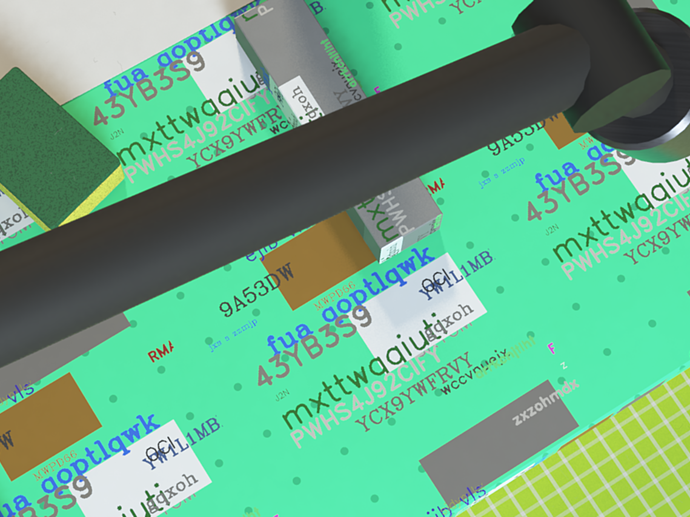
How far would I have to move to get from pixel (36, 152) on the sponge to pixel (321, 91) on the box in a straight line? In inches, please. ~7.6 in.
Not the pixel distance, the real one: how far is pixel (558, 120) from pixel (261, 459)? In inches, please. ~12.2 in.
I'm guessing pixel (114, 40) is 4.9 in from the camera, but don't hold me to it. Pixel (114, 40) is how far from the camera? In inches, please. ~49.3 in.
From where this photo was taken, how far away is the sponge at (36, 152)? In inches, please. ~47 in.
